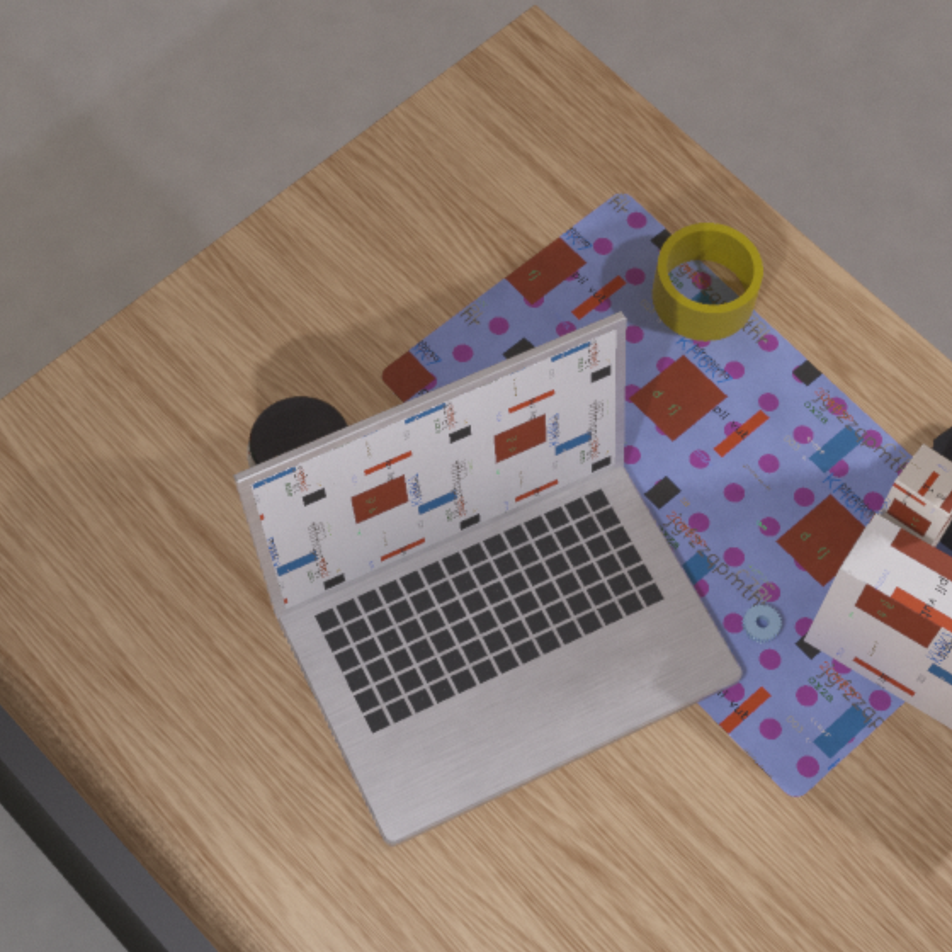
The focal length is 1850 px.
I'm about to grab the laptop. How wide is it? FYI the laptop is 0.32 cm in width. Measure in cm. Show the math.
0.32 cm can't be right, so I'll go by the picture.
Depth ≈ 151.5 cm
Edge pixels: (299, 667), (653, 517)
Apparent size = √((653 - 299)² + (667 - 517)²) = 384 px
Physical size = depth × apparent size / focal length = 151.5 × 384 / 1850 = 31.4 cm
